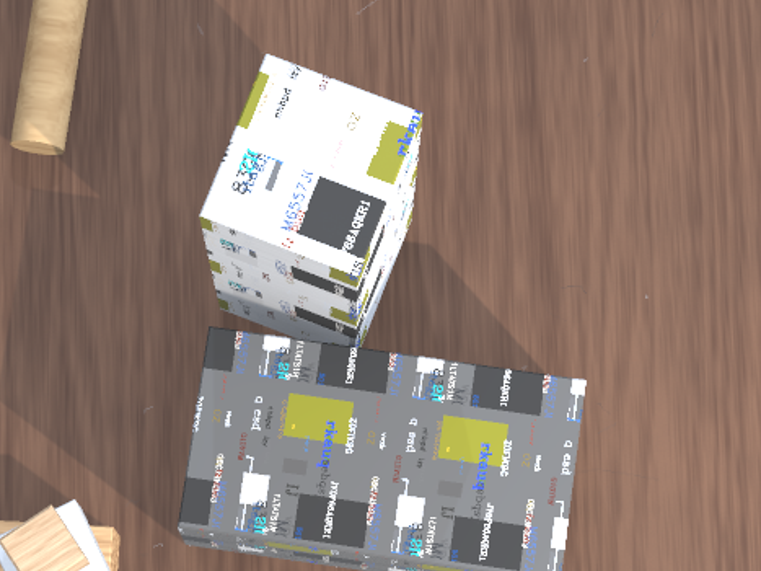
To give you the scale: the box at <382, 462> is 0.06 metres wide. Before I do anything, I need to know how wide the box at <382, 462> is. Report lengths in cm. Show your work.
True size = 6.0 cm (given)
There's nothing to calculate: the width is 6.0 cm.
